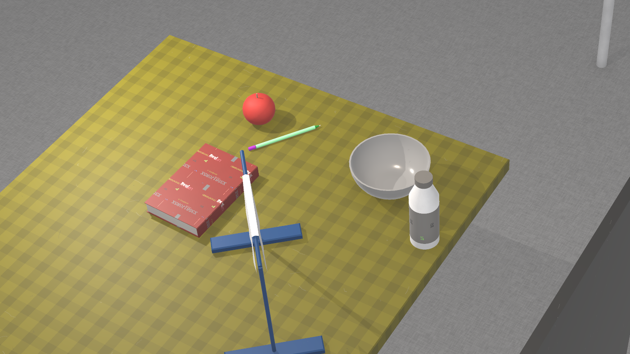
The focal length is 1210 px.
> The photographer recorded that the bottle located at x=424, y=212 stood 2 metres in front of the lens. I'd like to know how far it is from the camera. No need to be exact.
That's given as 2 metres.
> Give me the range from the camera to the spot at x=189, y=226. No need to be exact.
Depth: 2.1 metres.
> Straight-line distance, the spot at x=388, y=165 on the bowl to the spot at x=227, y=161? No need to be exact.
It comes to 0.3 metres.
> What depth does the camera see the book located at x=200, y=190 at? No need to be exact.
2.2 metres from the camera.
